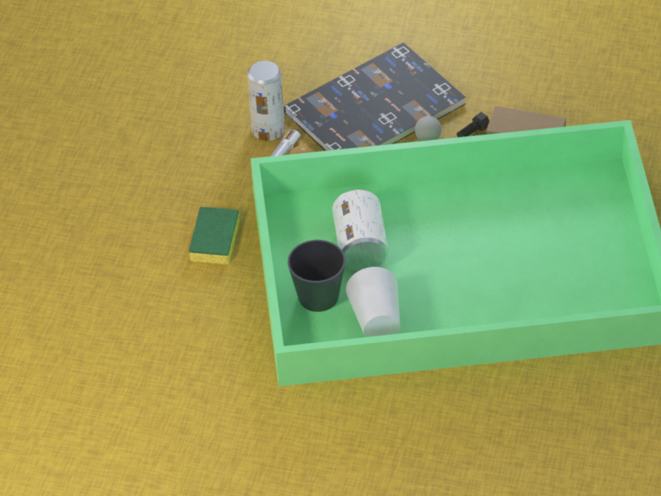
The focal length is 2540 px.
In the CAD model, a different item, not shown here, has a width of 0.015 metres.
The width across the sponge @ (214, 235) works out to 0.07 metres.
